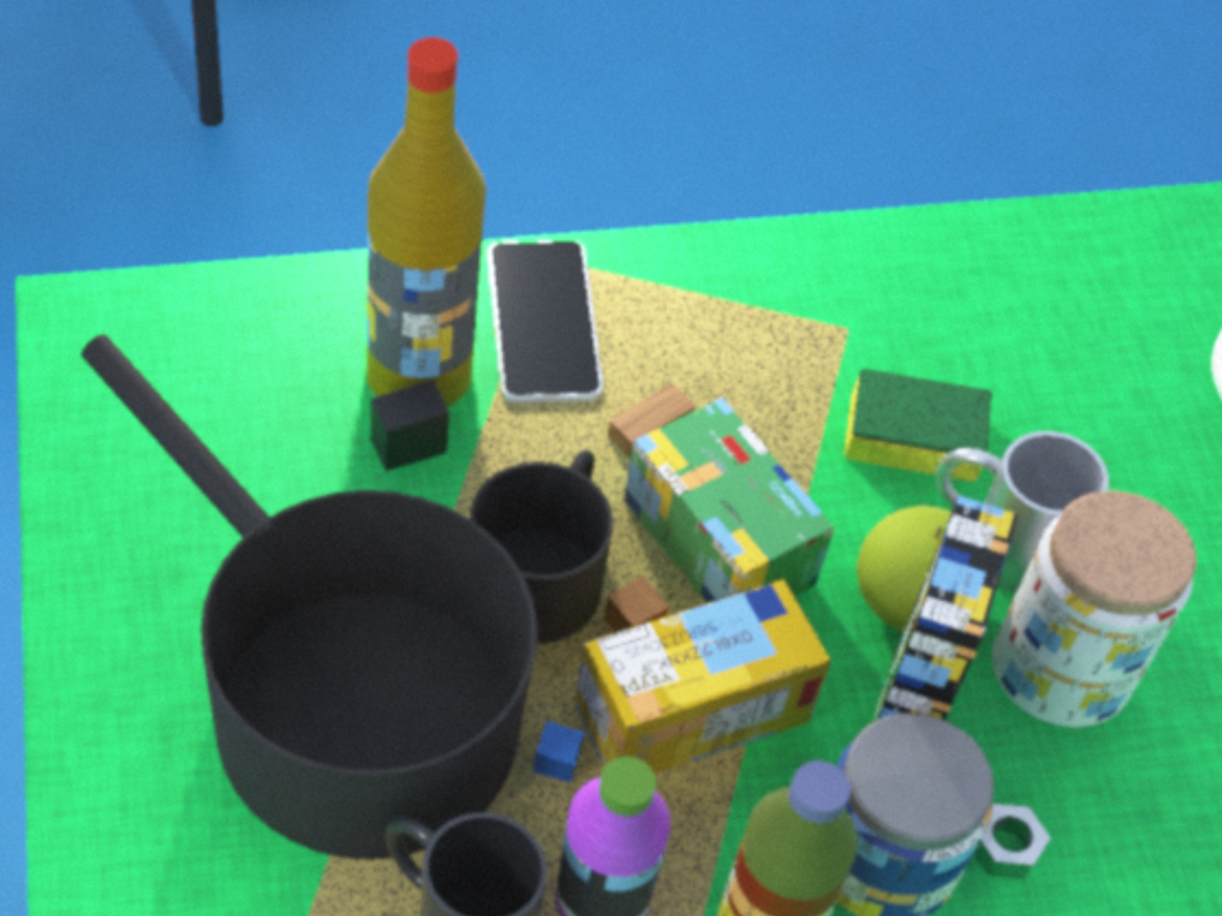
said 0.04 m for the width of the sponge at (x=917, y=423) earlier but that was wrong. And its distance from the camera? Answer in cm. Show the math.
Real size ≈ 6.4 cm
Edges: (912, 468), (927, 380)
Size in pixels = √((927 - 912)² + (468 - 380)²) = 89 px
Focal length ≈ 2170 px
Depth = focal length × real size / size in pixels = 2170 × 6.4 / 89 = 156.0 cm
